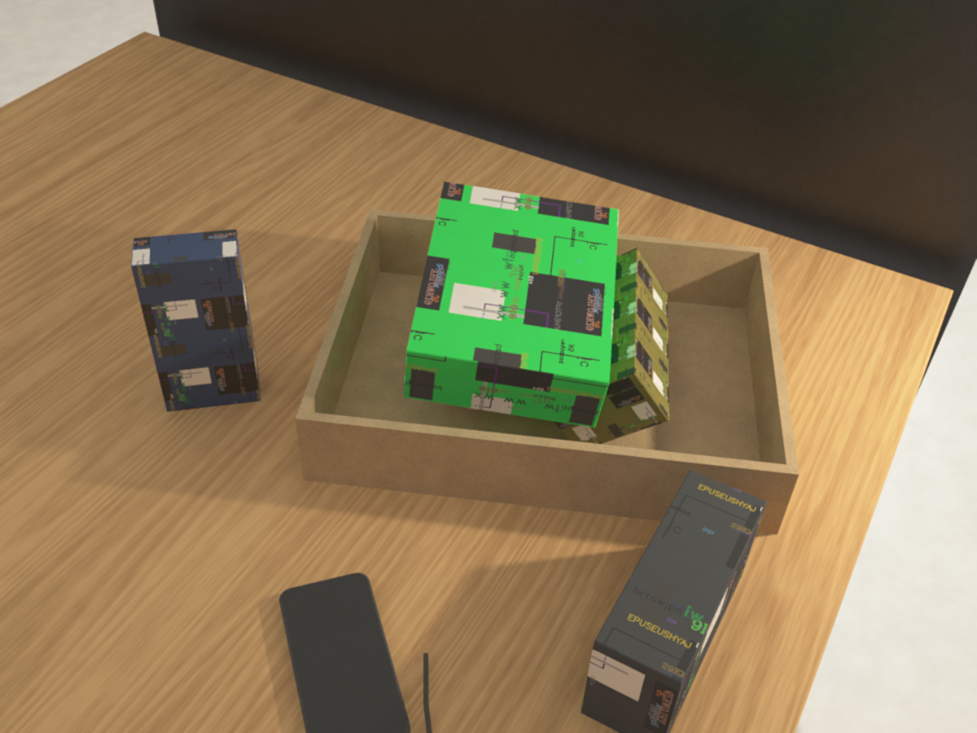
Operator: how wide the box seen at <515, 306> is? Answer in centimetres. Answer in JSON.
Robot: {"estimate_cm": 16.2}
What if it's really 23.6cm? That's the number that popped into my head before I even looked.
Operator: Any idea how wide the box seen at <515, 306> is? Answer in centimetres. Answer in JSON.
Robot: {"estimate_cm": 16.2}
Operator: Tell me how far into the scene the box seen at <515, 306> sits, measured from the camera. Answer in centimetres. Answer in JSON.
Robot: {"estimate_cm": 86.3}
